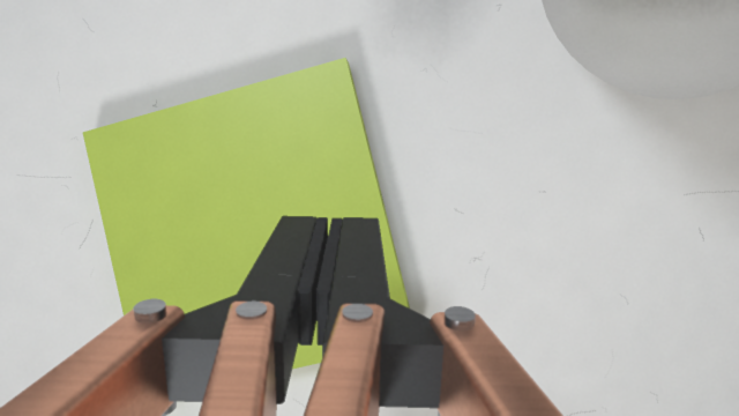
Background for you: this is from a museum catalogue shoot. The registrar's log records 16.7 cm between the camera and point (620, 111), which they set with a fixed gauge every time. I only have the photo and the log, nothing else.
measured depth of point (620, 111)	16.7 cm
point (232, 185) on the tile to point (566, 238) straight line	9.7 cm
